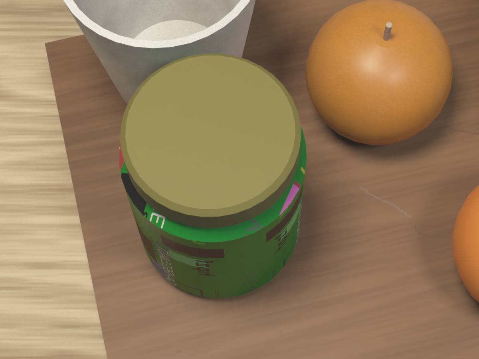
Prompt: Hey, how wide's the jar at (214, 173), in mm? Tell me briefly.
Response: Width-wise, the jar at (214, 173) comes in at 66 millimetres.

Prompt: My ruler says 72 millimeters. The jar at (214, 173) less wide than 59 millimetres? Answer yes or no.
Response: No.

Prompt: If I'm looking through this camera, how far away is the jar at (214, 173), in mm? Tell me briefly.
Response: Measured from the camera, the jar at (214, 173) is 378 millimetres away.

